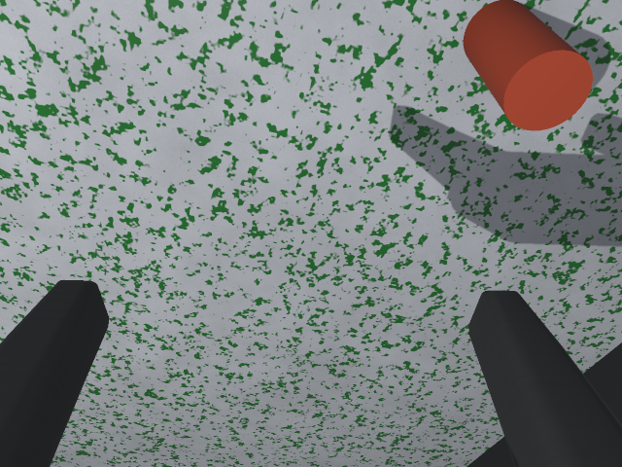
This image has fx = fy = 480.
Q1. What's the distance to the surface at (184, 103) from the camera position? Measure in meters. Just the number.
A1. 0.248

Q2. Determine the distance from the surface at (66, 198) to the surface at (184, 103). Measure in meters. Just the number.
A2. 0.103

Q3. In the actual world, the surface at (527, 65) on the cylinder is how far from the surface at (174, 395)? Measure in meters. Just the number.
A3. 0.392

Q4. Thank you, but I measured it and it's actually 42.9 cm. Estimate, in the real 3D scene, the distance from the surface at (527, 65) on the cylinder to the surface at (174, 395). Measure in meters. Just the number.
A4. 0.429

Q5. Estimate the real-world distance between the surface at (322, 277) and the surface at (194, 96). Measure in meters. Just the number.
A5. 0.165

